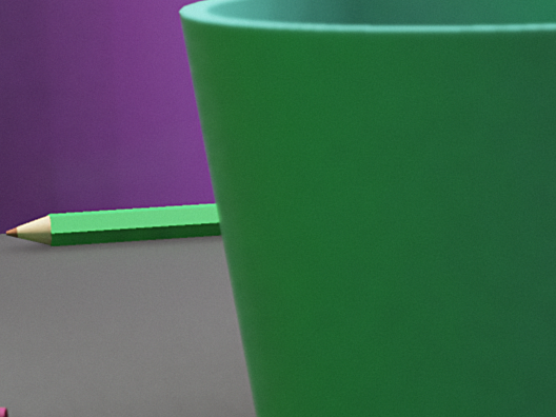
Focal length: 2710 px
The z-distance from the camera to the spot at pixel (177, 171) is 71.7cm.
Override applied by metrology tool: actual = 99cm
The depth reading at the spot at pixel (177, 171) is 99cm.
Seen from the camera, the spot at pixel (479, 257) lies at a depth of 40.1cm.
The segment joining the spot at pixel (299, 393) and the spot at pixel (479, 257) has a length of 4.3cm.
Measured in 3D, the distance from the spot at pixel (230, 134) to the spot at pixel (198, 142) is 56.7cm.
